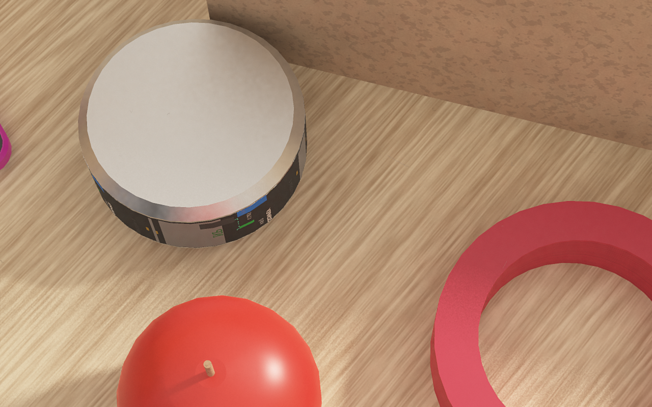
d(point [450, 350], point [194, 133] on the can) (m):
0.12
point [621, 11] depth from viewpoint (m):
0.41
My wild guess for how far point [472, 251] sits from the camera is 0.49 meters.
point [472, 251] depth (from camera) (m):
0.45
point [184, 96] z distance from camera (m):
0.47
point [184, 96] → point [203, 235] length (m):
0.05
